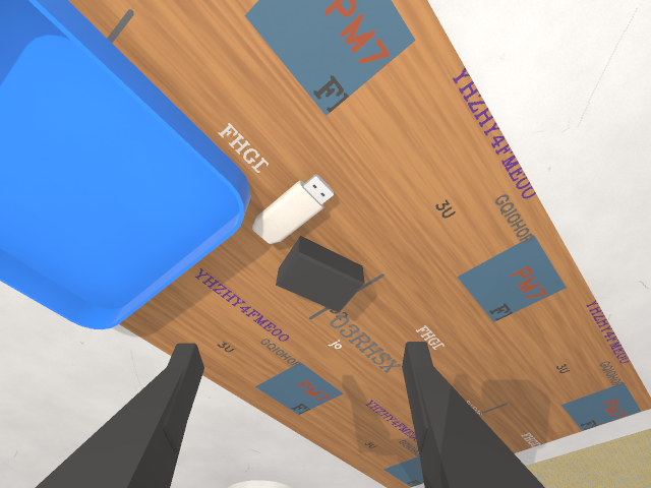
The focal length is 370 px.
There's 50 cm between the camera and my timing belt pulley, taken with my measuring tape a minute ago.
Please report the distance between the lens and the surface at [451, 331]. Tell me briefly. The depth of the surface at [451, 331] is 25.8 cm.
